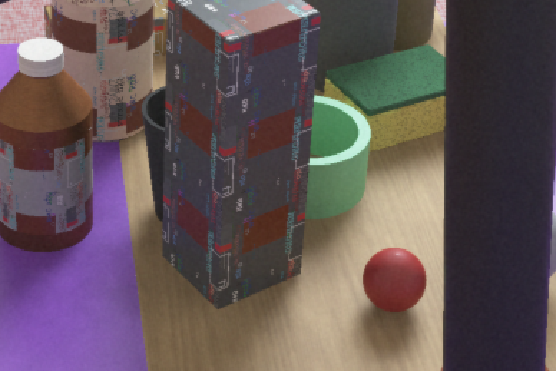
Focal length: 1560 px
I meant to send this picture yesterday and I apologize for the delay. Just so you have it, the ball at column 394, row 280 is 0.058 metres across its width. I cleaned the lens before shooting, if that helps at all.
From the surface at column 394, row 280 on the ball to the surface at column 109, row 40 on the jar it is 0.398 metres.
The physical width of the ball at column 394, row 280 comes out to 0.058 metres.
